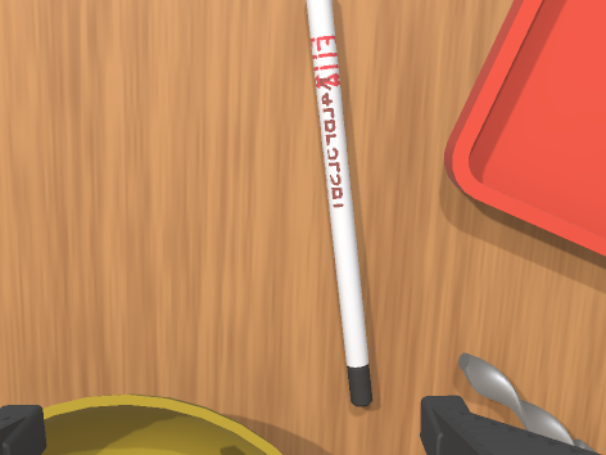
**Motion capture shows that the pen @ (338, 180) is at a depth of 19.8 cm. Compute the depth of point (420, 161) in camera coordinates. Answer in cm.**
20.4 cm

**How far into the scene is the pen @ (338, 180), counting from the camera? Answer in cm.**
19.8 cm

